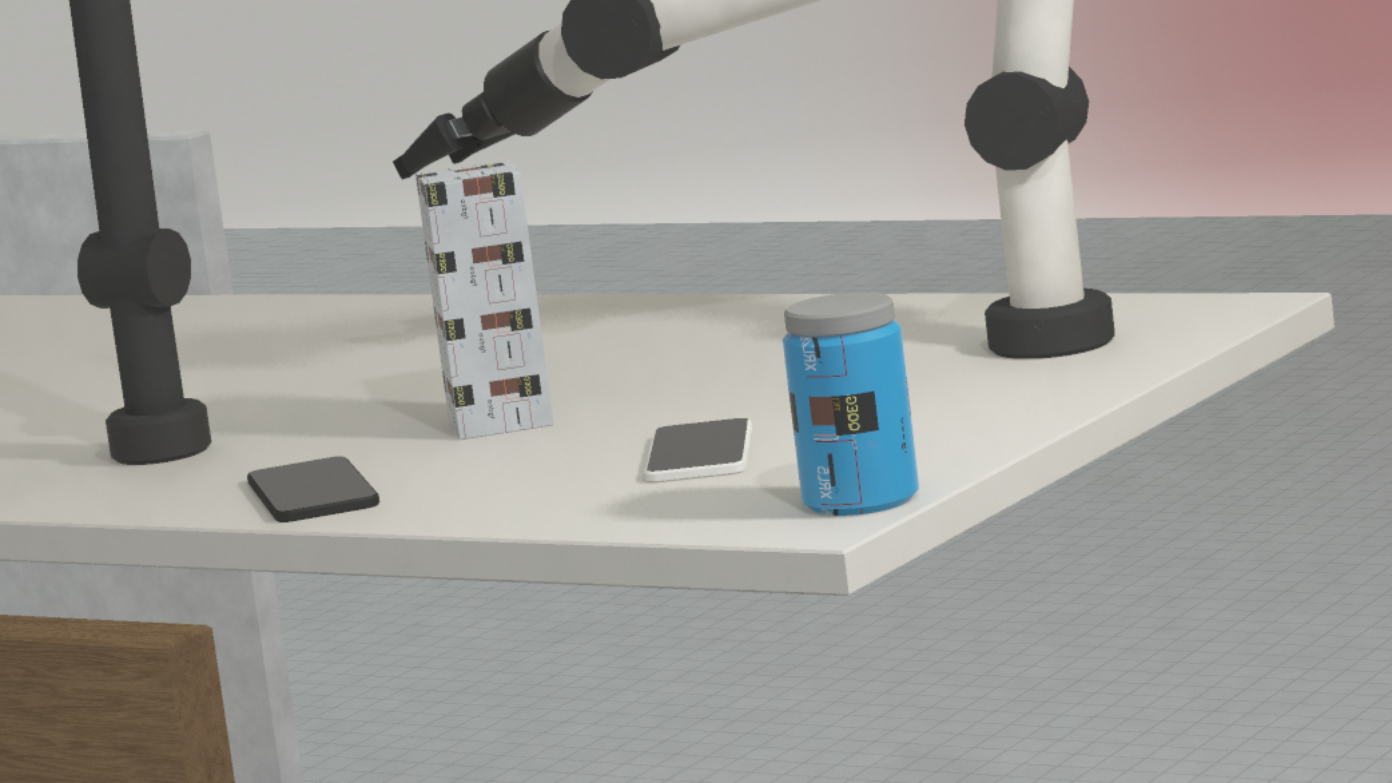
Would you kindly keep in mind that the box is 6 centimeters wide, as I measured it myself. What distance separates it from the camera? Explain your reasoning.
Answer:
True span = 6.0 cm (your figure)
Opposite edges: (433, 306), (536, 292)
Apparent span = √((536 − 433)² + (306 − 292)²) = 104 px
Focal length ≈ 4310 px
Distance from the camera = focal length × true span ÷ apparent span = 4310 × 6.0 ÷ 104 = 248.7 cm
